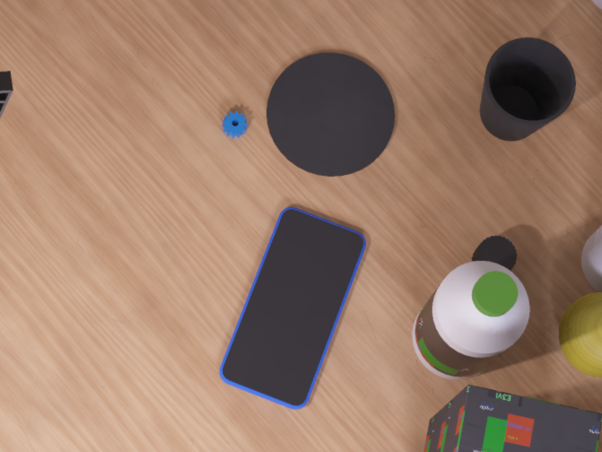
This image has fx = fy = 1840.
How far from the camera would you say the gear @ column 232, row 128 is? approx. 4.8 feet
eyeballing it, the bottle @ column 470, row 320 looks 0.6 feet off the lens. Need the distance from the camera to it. approx. 4.3 feet
